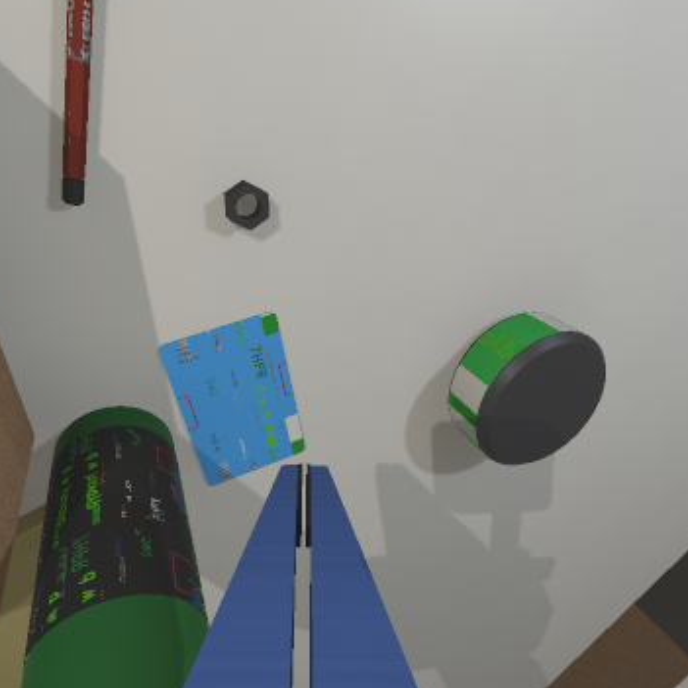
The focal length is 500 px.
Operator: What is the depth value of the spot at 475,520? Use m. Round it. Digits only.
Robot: 0.36
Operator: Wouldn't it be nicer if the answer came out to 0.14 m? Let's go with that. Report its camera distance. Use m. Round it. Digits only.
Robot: 0.36
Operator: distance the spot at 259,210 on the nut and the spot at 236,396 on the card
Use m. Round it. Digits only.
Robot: 0.09
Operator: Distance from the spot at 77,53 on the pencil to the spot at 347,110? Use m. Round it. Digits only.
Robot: 0.1
